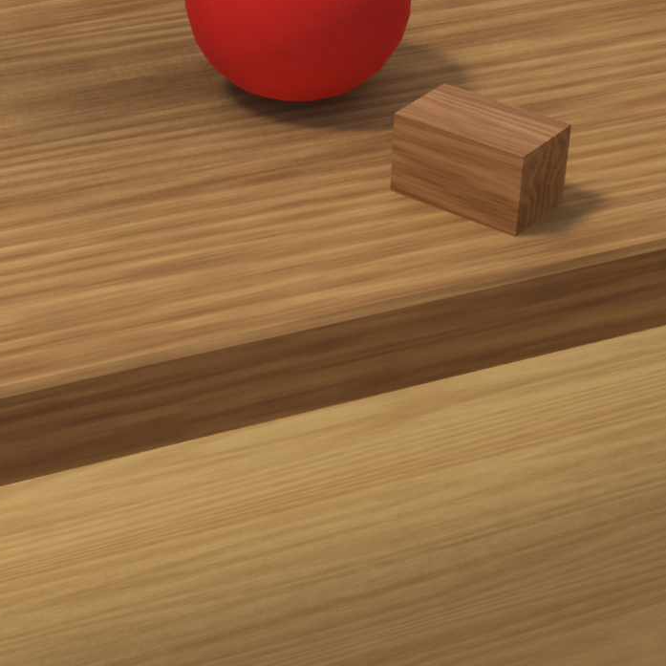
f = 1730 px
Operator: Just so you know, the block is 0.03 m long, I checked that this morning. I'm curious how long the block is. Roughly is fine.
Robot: 0.03 m
